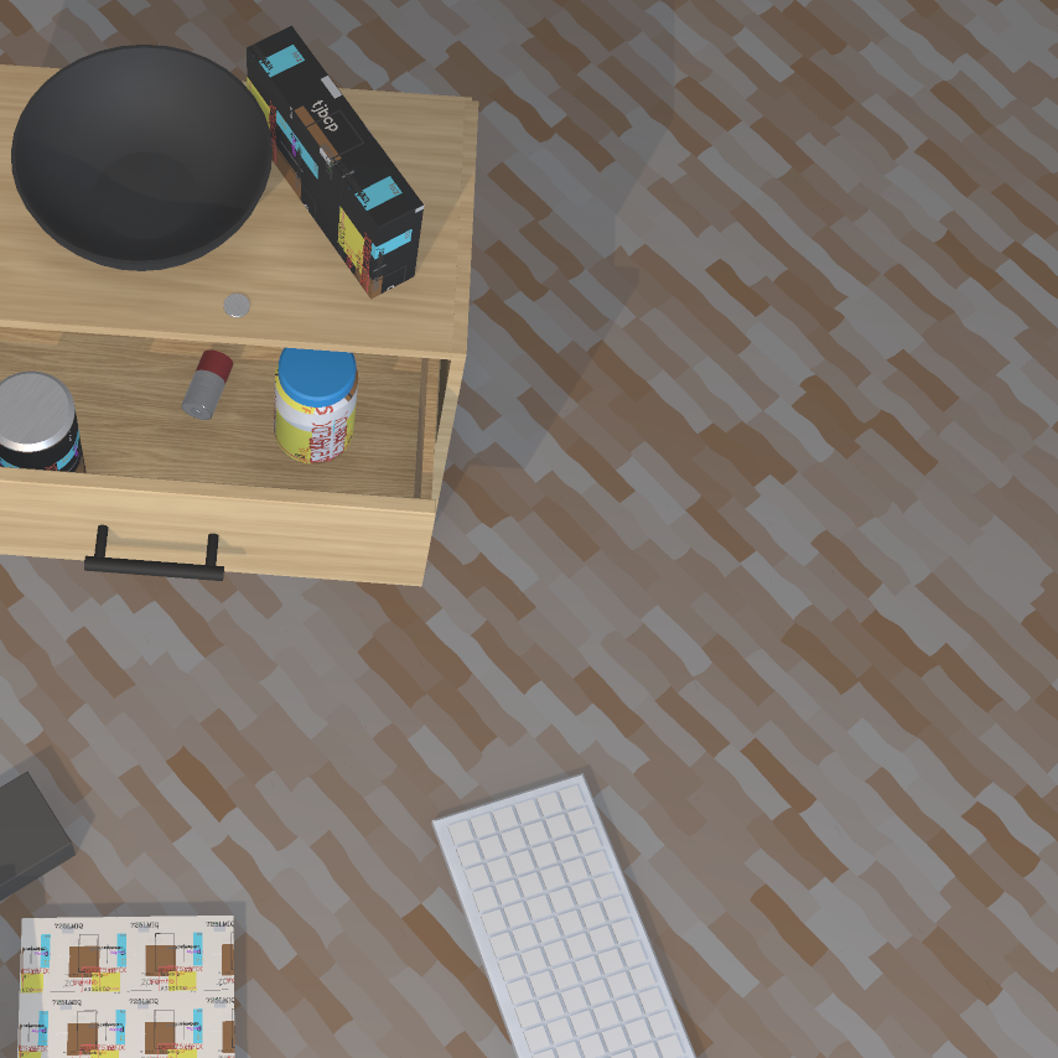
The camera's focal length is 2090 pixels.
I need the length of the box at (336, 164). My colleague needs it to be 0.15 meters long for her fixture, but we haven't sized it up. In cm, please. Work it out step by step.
Depth ≈ 151.1 cm
Edges: (251, 46), (414, 275)
Size in the image = √((414 − 251)² + (275 − 46)²) = 281 px
Real size = depth × size in the image ÷ focal length = 151.1 × 281 ÷ 2090 = 20.3 cm
